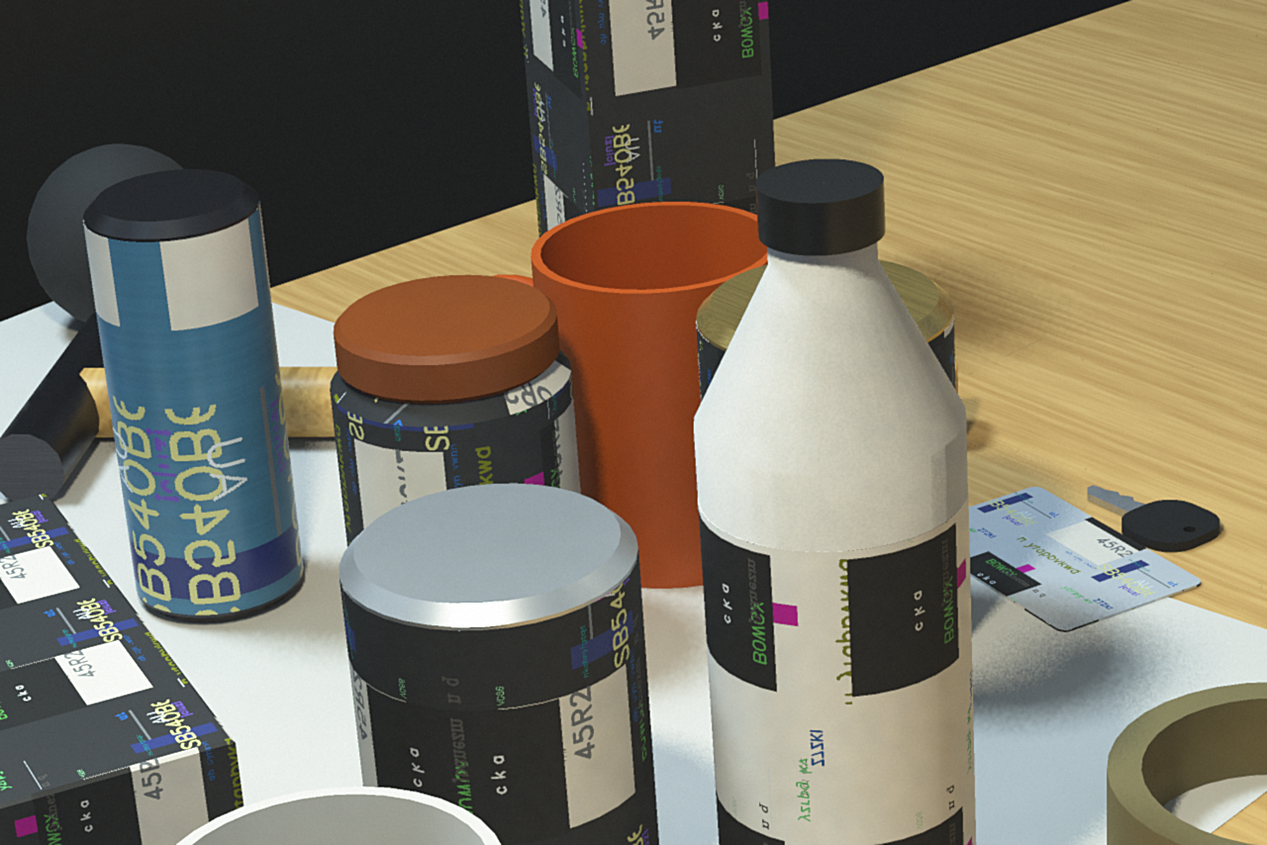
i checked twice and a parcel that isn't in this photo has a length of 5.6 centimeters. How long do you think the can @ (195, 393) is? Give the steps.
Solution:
Distance ~ 97.7 cm
Endpoints: (165, 171), (229, 620)
Apparent span = sqrt((229 - 165)**2 + (620 - 171)**2) = 454 px
Focal length ~ 3180 px
True span = distance * apparent span / focal length = 97.7 * 454 / 3180 = 13.9 cm
